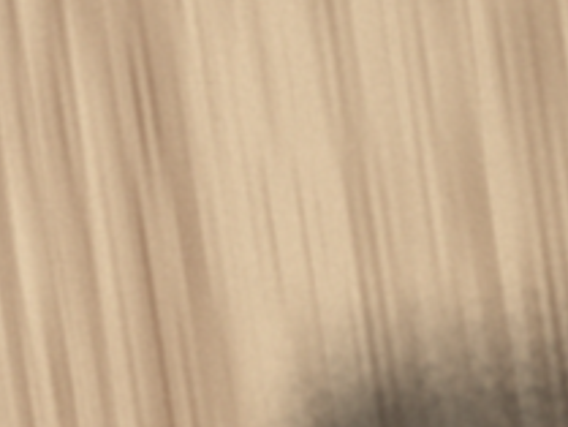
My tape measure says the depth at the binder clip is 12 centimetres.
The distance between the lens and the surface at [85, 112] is 23 centimetres.
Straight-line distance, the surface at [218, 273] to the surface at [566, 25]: 8 centimetres.
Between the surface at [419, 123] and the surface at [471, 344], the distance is 4 centimetres.
